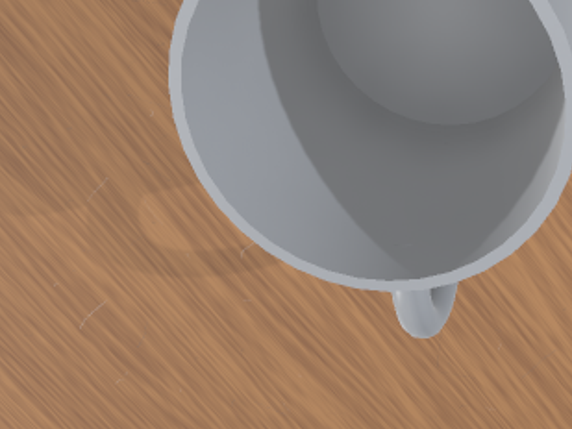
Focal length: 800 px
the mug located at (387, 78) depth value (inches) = 10
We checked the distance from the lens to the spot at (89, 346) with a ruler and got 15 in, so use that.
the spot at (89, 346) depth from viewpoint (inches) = 15
